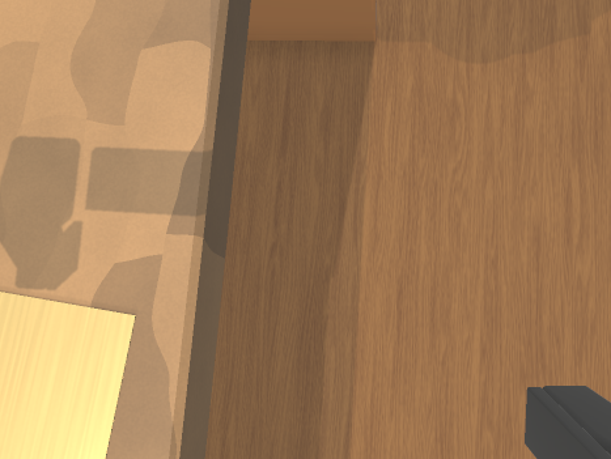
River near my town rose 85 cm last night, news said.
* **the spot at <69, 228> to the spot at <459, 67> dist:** 88 cm
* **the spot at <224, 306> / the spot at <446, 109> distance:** 41.2 cm
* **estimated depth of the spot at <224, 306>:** 95.4 cm
